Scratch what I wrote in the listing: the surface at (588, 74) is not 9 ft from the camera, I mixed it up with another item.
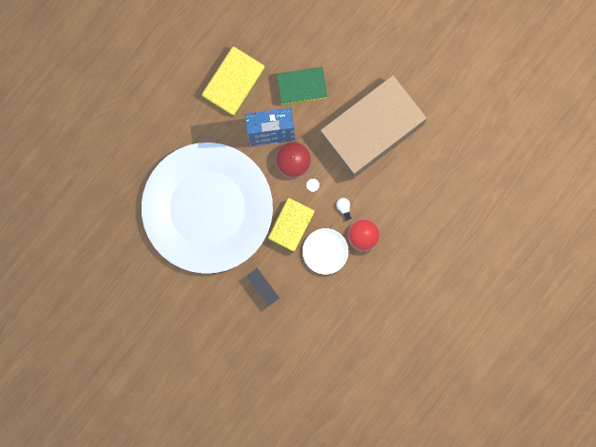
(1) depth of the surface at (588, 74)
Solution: Roughly 12 ft.
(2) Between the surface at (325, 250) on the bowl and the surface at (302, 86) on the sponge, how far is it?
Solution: 1 ft
